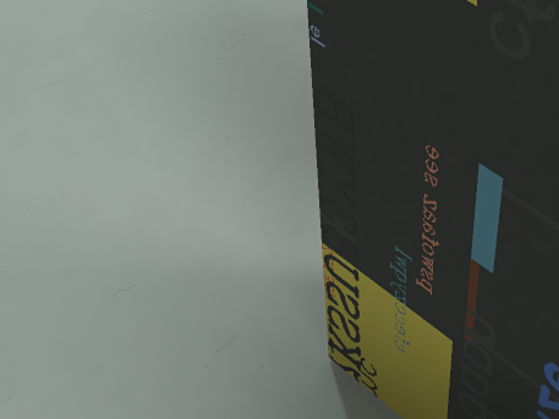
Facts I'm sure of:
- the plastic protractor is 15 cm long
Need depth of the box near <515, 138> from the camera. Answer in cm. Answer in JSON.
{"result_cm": 24.9}
